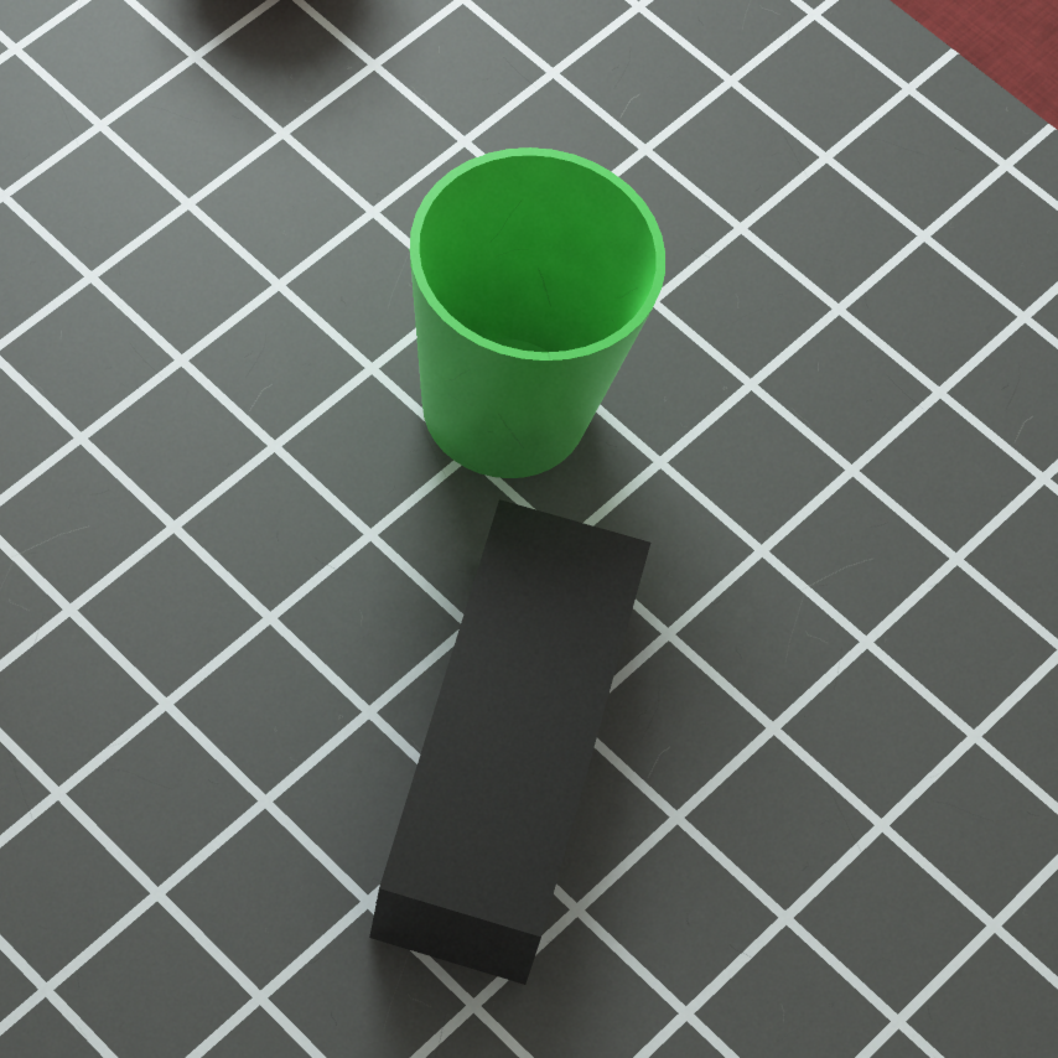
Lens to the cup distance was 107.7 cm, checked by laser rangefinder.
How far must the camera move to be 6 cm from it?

101.7 cm

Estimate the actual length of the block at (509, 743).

15.7 cm

